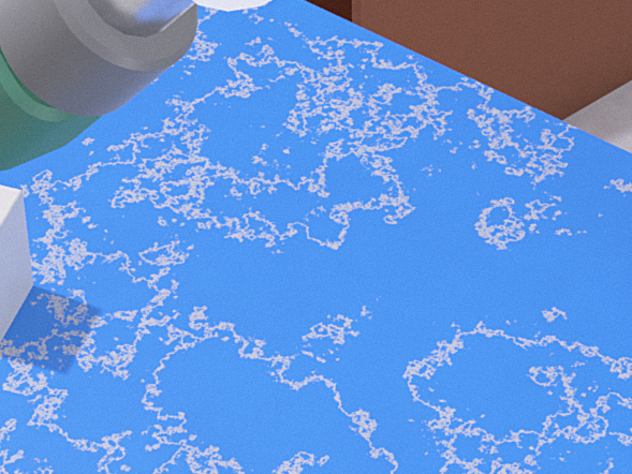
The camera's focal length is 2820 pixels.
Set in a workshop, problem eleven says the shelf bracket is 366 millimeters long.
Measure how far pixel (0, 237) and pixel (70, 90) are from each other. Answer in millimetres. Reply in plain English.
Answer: Going straight from pixel (0, 237) to pixel (70, 90) covers 520 millimeters.
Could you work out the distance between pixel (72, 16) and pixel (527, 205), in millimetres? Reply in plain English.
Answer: The distance from pixel (72, 16) to pixel (527, 205) is 688 millimeters.
